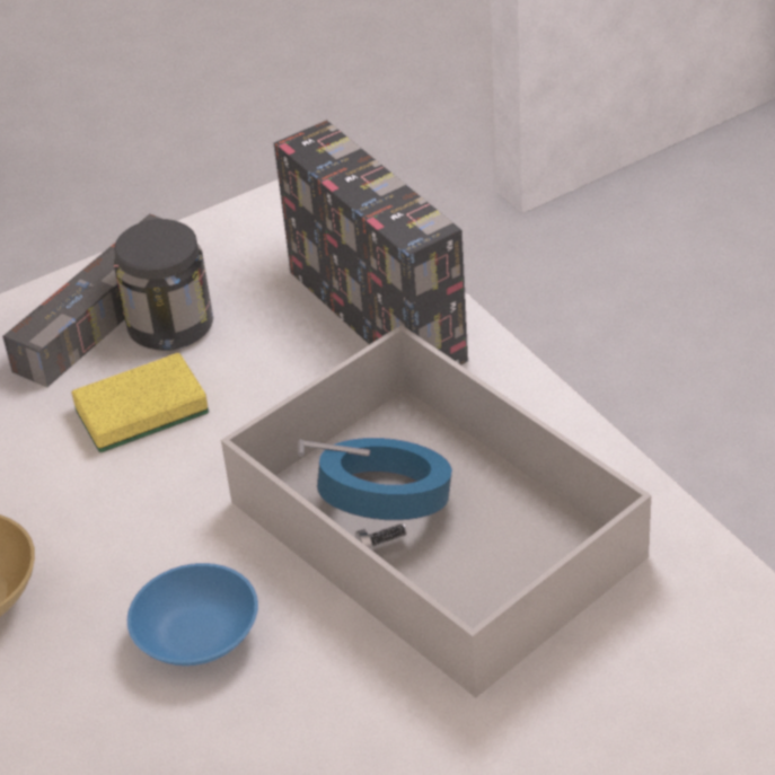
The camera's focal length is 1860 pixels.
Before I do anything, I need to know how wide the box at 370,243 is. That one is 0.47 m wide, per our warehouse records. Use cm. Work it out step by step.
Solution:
Actual size = 47.0 cm (your figure)
So the width is 47.0 cm.
